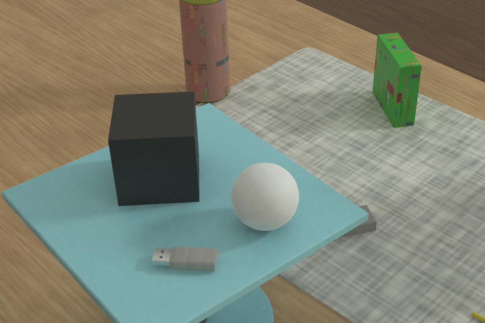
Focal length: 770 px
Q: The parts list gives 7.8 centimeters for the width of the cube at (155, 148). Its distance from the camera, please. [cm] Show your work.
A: Real size = 7.8 cm, as given
Opposite edges: (109, 150), (198, 146)
Size in the image = sqrt((198 - 109)^2 + (150 - 146)^2) = 89 px
Depth = focal length * real size / size in the image = 770 * 7.8 / 89 = 67.5 cm
